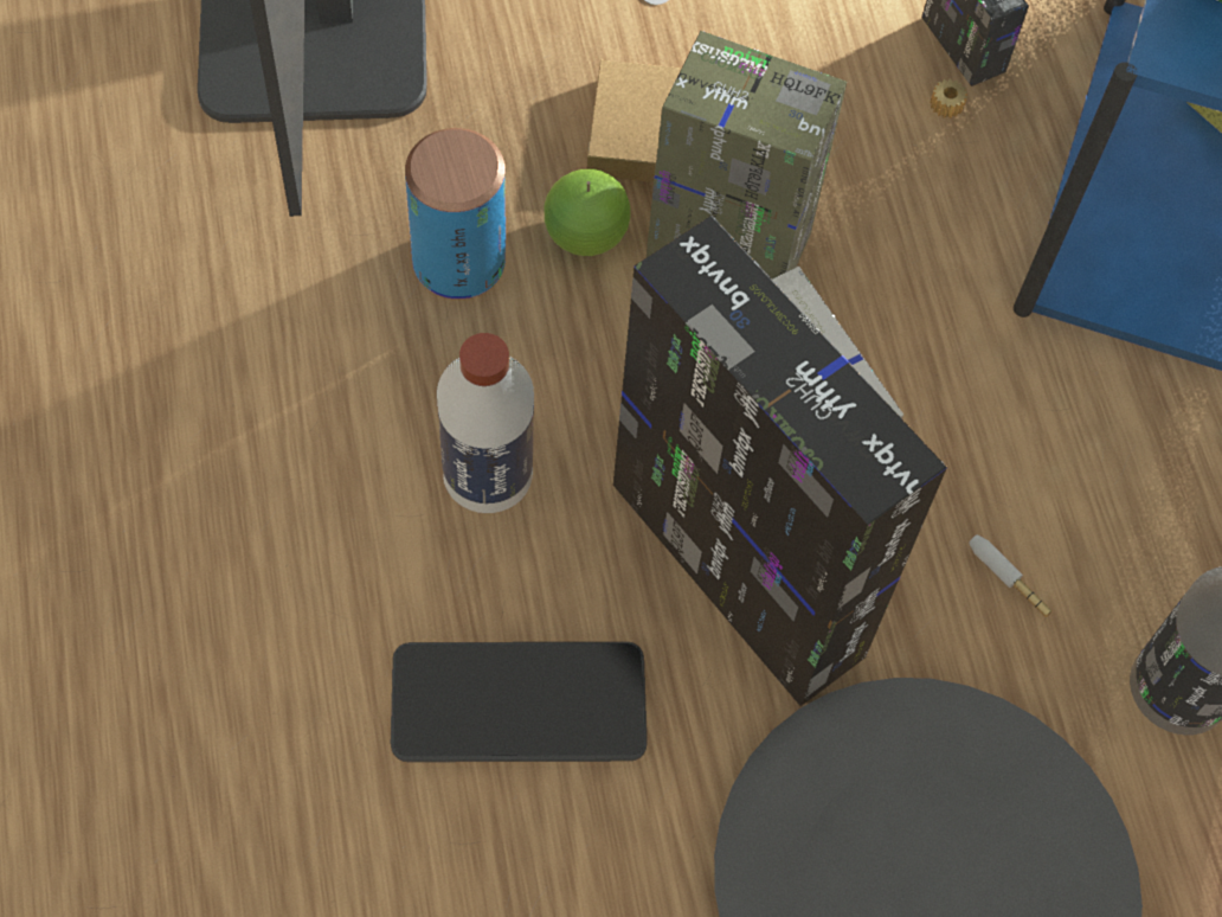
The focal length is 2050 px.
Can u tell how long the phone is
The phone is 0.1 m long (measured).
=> 0.1 m
